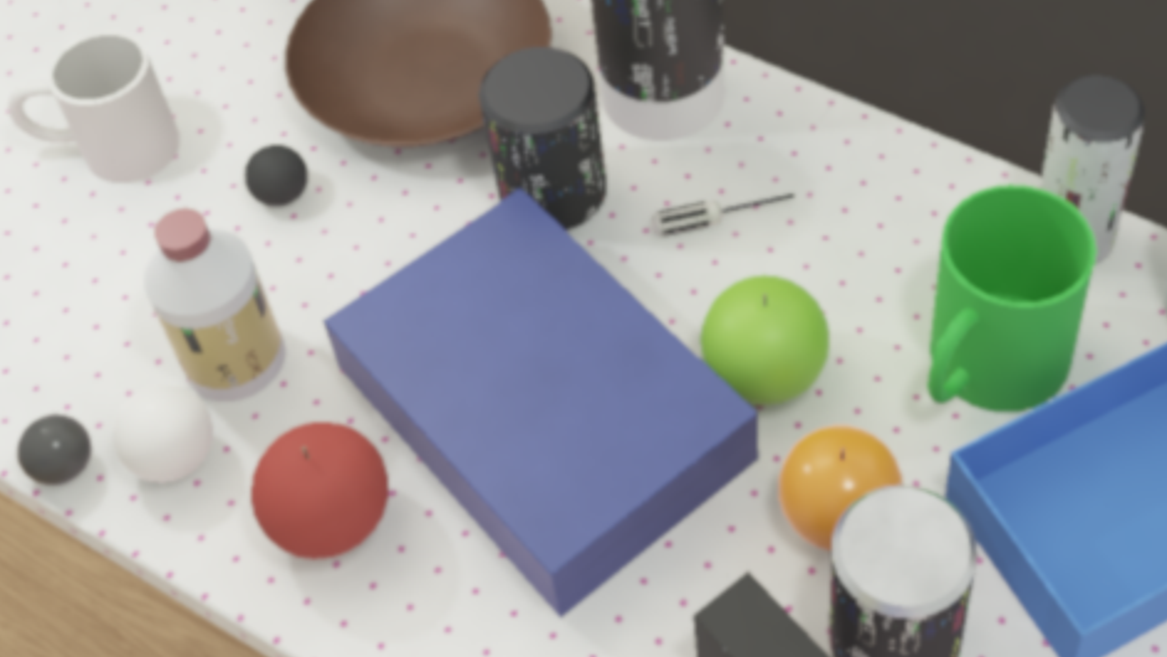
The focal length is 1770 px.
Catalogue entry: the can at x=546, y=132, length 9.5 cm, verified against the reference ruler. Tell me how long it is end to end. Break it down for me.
True size = 9.5 cm (as stated)
There's nothing to calculate: the length is 9.5 cm.
